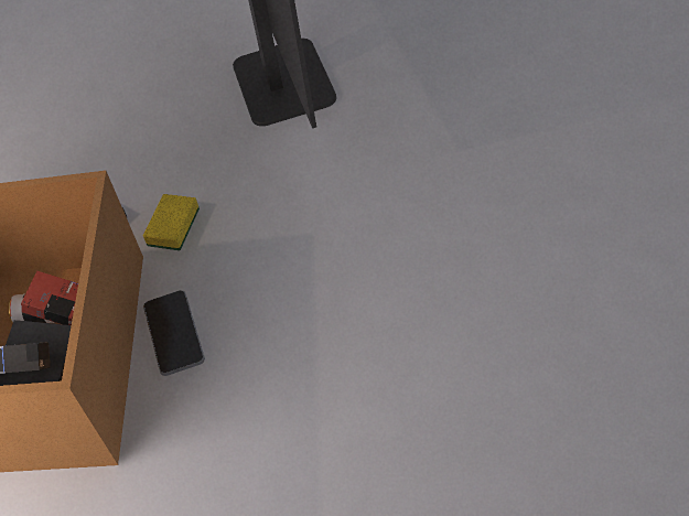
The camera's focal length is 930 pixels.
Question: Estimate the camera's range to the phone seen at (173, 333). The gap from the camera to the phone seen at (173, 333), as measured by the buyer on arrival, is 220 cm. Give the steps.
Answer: Depth = 220.0 cm (as stated)
No estimate is needed, so the answer is 220.0 cm.
